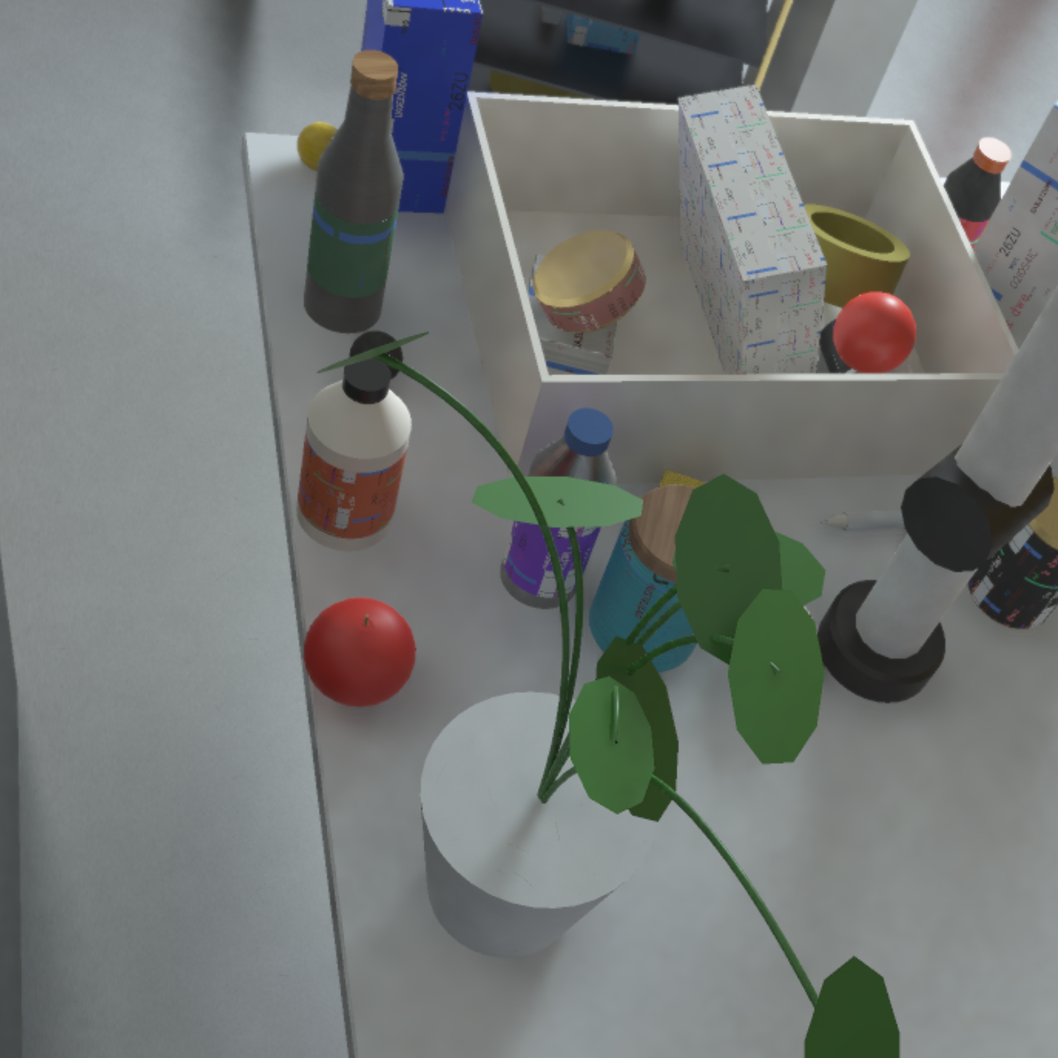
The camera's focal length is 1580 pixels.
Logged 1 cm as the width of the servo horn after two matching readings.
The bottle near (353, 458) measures 6 cm across.
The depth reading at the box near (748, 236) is 118 cm.
